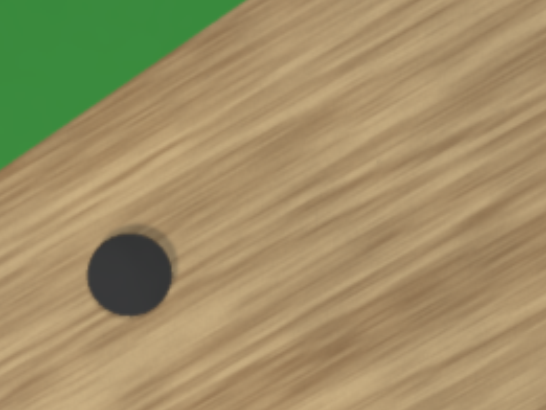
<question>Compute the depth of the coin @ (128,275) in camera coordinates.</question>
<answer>7.2 in</answer>
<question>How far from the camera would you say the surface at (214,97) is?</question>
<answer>7.1 in</answer>
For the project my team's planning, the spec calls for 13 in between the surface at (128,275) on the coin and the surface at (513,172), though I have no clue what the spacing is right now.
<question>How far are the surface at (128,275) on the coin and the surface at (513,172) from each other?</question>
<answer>3.7 in</answer>
